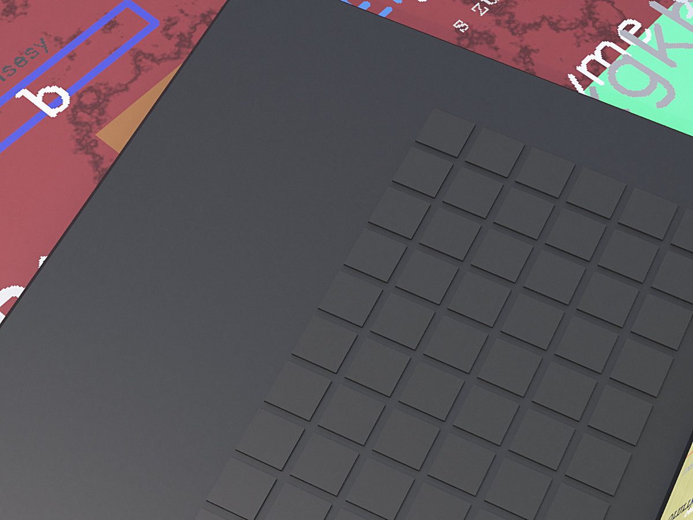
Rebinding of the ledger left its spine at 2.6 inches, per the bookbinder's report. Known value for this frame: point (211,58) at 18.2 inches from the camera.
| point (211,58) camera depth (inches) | 18.2 |
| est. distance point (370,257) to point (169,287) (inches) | 2.1 |
